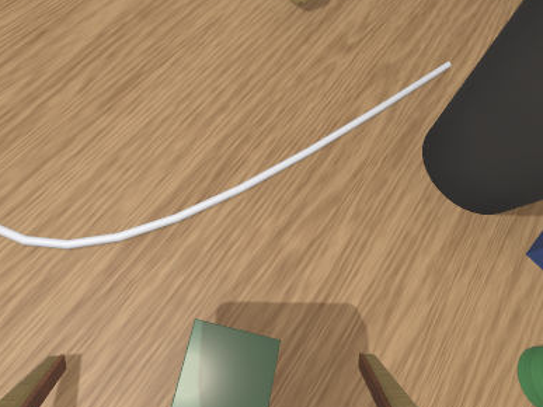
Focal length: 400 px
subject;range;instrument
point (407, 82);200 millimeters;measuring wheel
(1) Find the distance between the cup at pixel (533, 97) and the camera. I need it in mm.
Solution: Depth: 121 millimeters.
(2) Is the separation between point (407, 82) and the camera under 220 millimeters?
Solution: Yes
